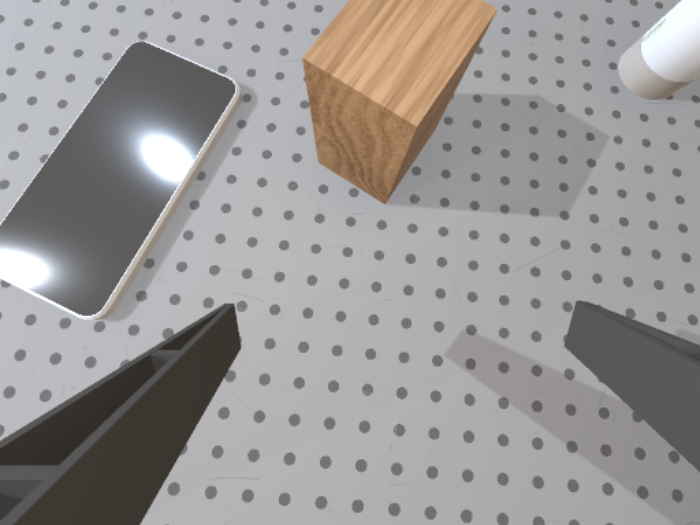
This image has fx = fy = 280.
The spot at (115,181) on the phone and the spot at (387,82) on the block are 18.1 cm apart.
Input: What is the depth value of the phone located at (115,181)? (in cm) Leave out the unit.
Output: 18.2
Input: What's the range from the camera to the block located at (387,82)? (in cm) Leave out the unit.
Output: 11.5
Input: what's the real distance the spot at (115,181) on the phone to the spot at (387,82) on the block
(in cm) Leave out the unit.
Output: 18.1
